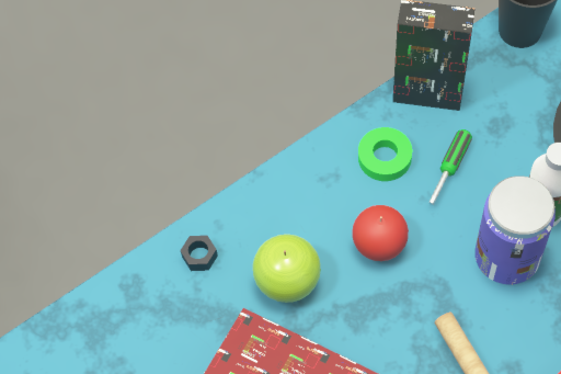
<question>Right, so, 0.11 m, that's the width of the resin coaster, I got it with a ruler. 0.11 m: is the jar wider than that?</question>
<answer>no</answer>
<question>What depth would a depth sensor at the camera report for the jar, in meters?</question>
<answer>1.34 m</answer>
